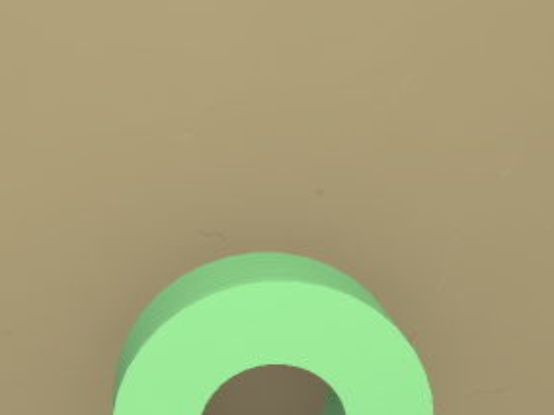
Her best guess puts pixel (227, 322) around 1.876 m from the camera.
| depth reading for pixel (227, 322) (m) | 0.175 |
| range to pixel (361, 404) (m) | 0.184 |
